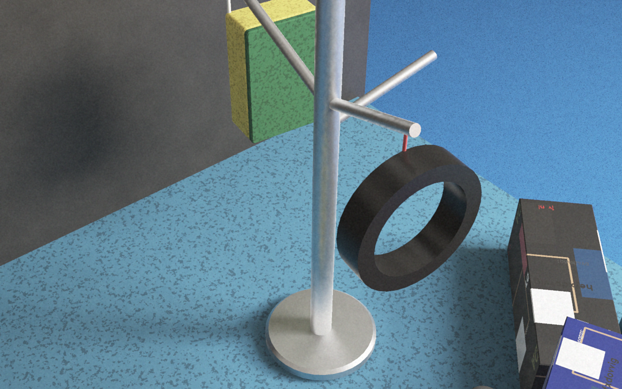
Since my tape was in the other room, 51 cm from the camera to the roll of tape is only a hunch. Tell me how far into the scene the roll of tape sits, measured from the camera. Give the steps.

Physical span ~ 9.7 cm
Edges: (353, 271), (462, 162)
Span in the image = sqrt((462 - 353)**2 + (271 - 162)**2) = 154 px
Focal length ~ 790 px
Distance = focal length * physical span / span in the image = 790 * 9.7 / 154 = 49.8 cm
